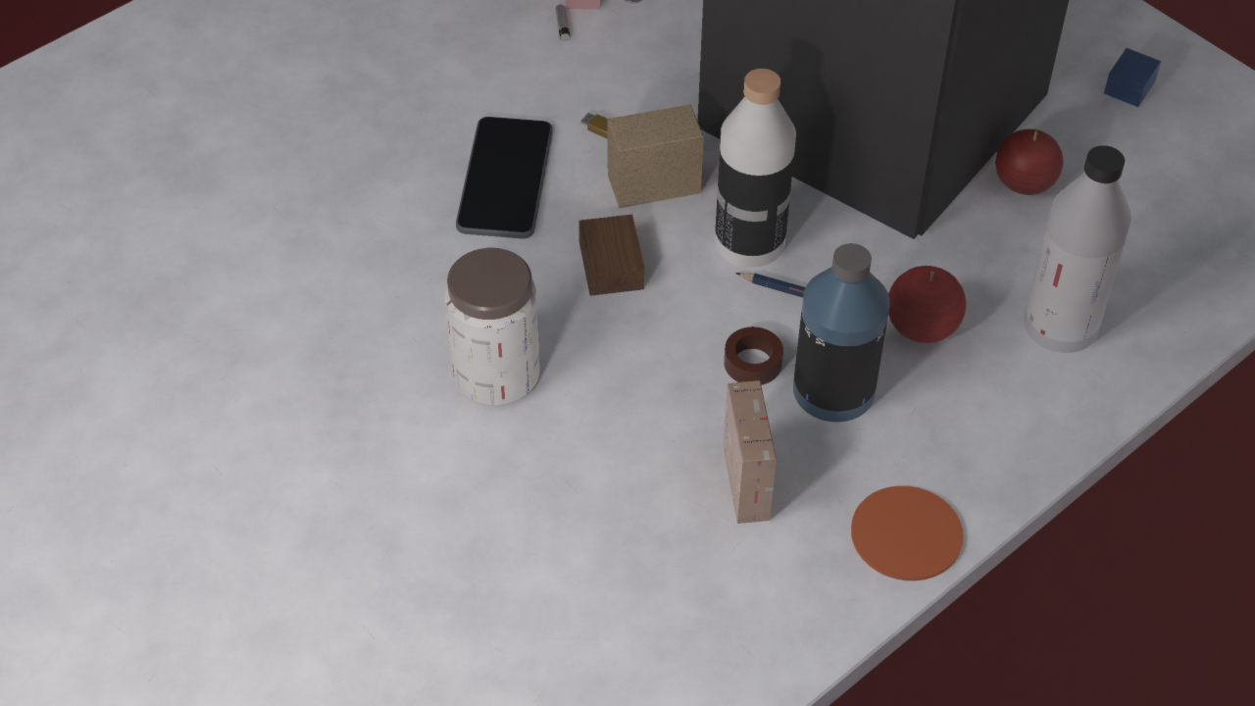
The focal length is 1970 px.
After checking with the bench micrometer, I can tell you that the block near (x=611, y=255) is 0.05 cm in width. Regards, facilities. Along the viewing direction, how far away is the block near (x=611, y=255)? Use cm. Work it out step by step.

0.05 cm can't be right, so I'll go by the picture.
Real size ≈ 5.2 cm
Edge pixels: (582, 258), (640, 251)
Apparent size = √((640 - 582)² + (258 - 251)²) = 58 px
Depth = focal length × real size / apparent size = 1970 × 5.2 / 58 = 176.6 cm
